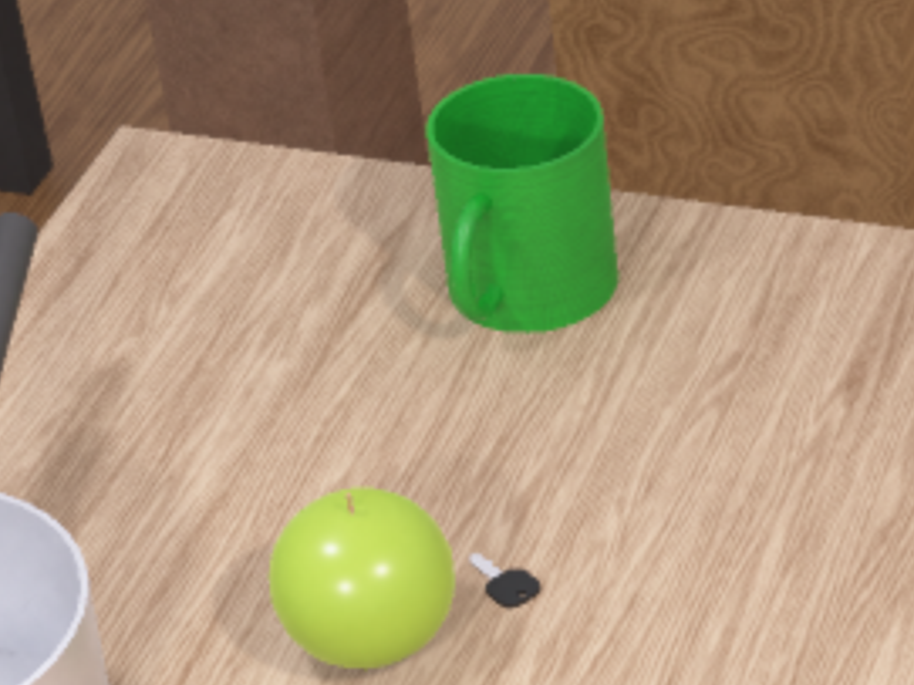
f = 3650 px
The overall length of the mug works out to 13 centimeters.
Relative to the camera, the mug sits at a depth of 179 centimeters.
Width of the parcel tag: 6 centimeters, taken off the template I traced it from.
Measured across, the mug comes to 8 centimeters.
